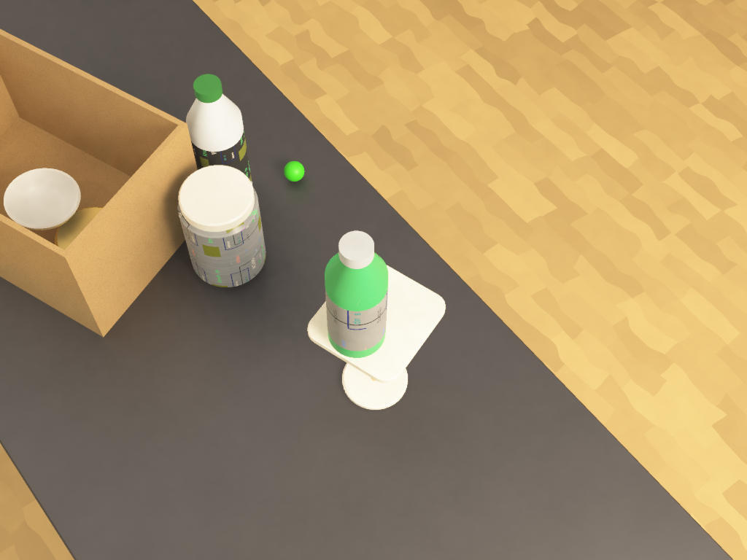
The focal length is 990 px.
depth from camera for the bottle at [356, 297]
85.6 cm.
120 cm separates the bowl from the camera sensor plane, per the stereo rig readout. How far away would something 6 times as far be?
720 cm.
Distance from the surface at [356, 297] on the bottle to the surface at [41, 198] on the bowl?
51.8 cm.
